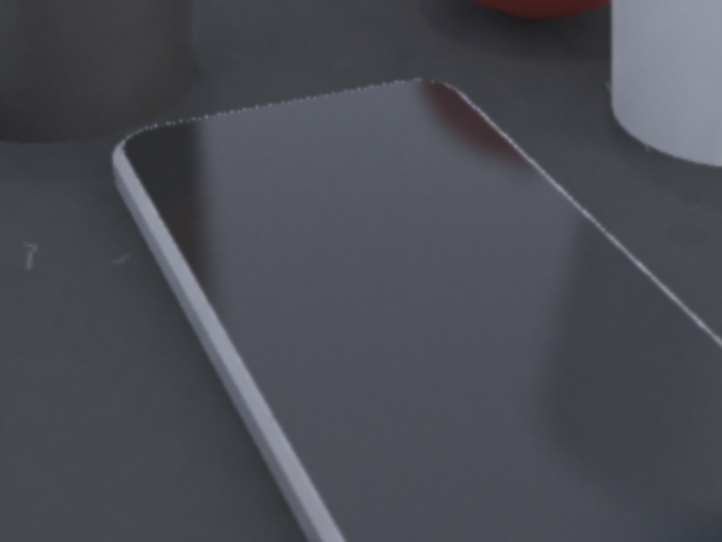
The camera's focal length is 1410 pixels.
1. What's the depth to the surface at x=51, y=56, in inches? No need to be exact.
Approx. 11 inches
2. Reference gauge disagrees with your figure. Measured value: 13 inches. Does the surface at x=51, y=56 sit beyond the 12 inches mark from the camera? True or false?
True
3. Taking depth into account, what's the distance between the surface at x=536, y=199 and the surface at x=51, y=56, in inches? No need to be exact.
Approx. 5 inches
